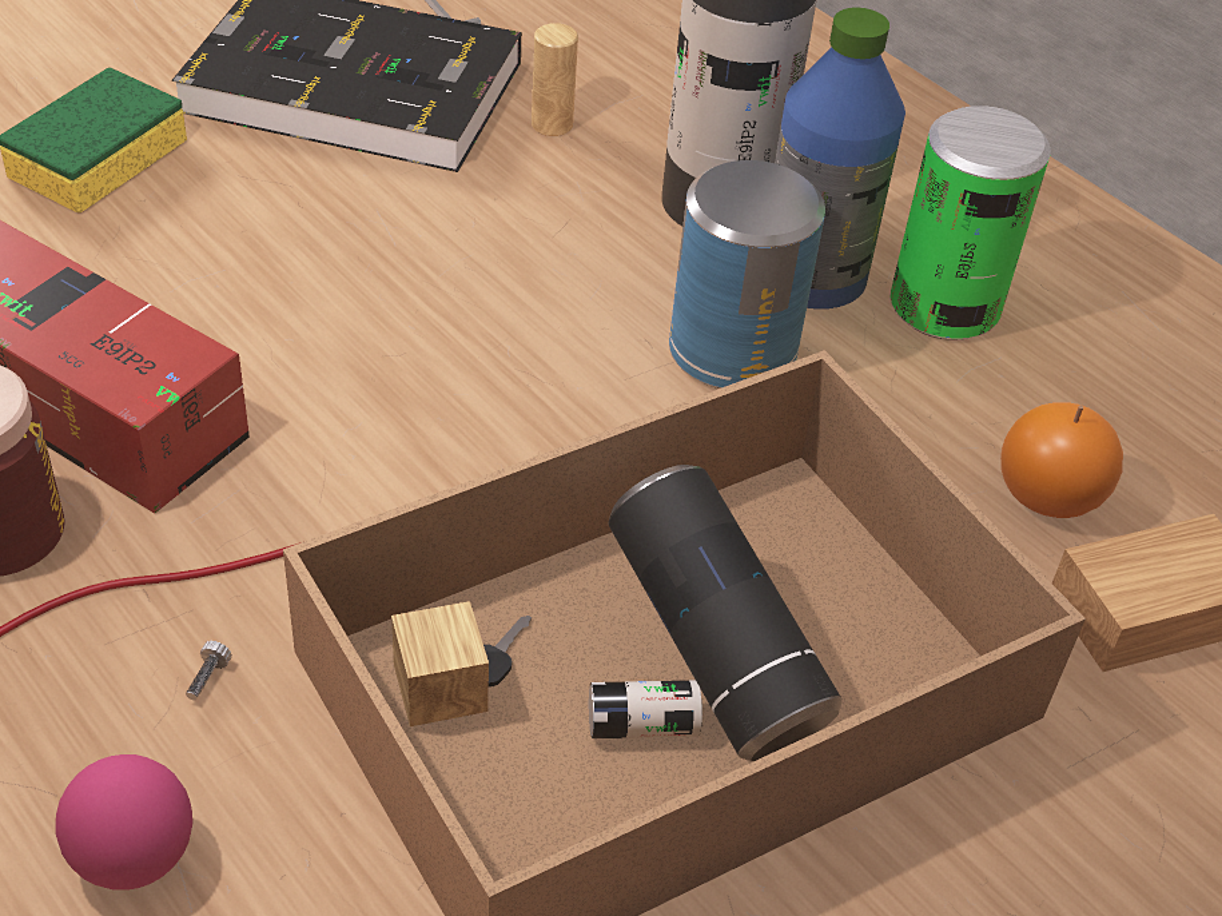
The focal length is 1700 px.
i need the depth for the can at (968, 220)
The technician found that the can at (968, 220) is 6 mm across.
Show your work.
6 mm can't be right, so I'll go by the picture.
Real size: about 6.4 cm
Opposite edges: (911, 208), (1025, 237)
Apparent size = sqrt((1025 - 911)^2 + (237 - 208)^2) = 118 px
Depth = focal length * real size / apparent size = 1700 * 6.4 / 118 = 92.2 cm
